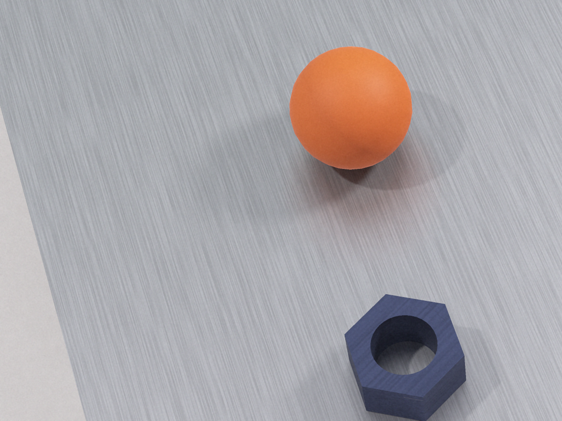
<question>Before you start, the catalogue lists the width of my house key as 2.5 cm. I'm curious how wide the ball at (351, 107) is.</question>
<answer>It's about 3.9 cm across.</answer>
